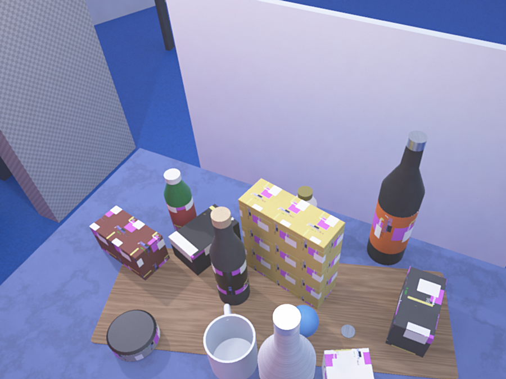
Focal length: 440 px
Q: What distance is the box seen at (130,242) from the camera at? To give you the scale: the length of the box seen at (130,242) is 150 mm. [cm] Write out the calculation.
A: True size ≈ 15.0 cm (as stated)
Edge pixels: (99, 219), (162, 264)
Size in pixels = sqrt((162 - 99)^2 + (264 - 219)^2) = 77 px
Distance = focal length * true size / size in pixels = 440 * 15.0 / 77 = 85.7 cm
